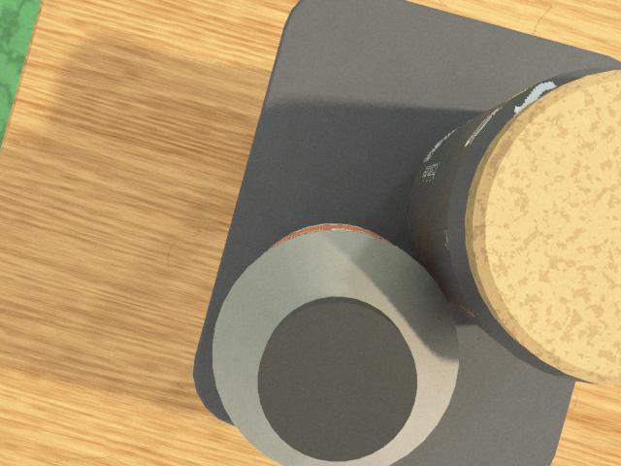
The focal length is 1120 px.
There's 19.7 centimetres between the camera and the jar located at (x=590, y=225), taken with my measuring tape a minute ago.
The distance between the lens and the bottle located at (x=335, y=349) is 21 centimetres.
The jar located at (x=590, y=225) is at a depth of 19.7 centimetres.
